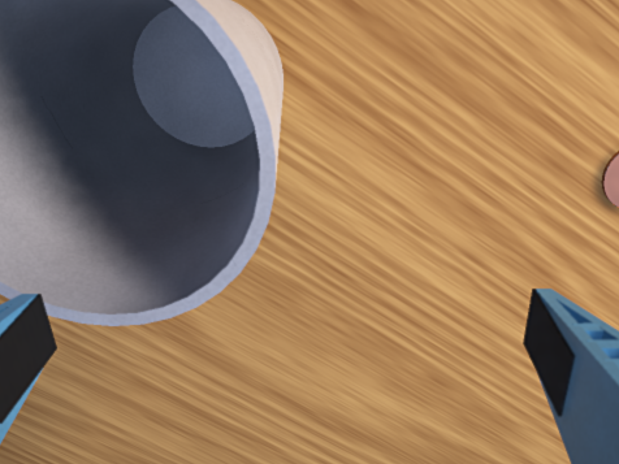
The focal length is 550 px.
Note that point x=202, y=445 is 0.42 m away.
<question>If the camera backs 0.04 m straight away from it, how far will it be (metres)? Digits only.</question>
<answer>0.46</answer>
